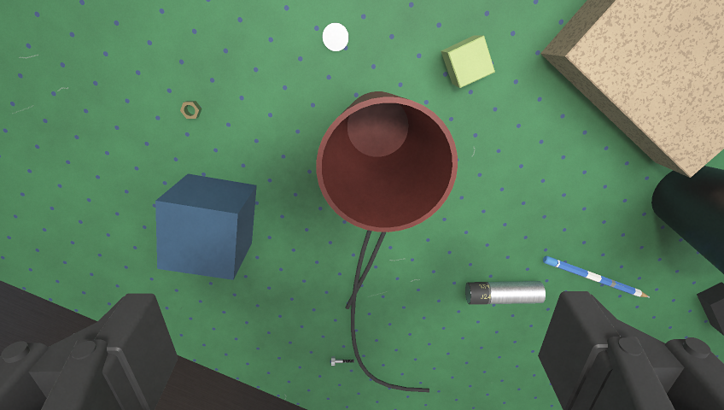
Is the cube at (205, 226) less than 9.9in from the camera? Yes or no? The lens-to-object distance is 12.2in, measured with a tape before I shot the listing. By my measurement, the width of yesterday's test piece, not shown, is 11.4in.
No.
